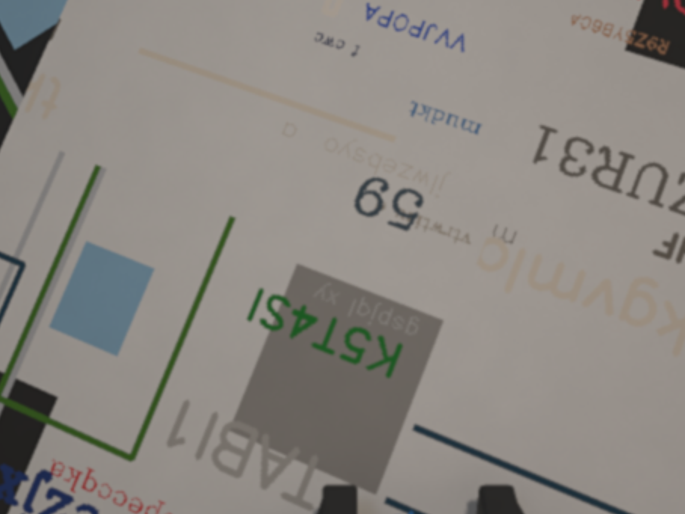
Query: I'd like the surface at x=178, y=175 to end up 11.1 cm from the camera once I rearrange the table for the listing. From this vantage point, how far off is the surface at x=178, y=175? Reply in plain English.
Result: The camera sees the surface at x=178, y=175 at a depth of 13.9 cm.
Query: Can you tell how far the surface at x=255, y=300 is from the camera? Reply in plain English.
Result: In camera coordinates, the surface at x=255, y=300 has a depth of 13.4 cm.
